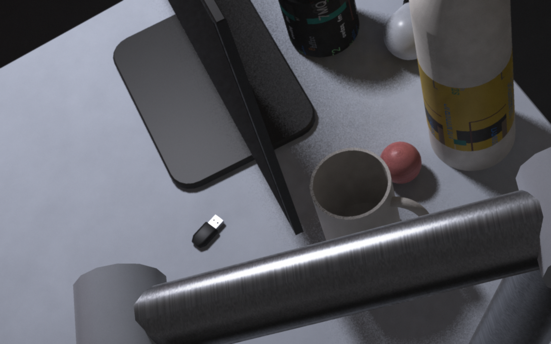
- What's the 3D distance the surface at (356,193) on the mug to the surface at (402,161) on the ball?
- 5.6 cm
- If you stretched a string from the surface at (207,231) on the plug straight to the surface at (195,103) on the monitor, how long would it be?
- 15.8 cm
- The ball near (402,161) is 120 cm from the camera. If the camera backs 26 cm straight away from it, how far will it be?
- 146 cm
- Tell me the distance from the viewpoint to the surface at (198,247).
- 123.8 cm
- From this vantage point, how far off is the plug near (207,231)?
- 123.6 cm
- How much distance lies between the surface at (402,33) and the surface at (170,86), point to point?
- 24.9 cm
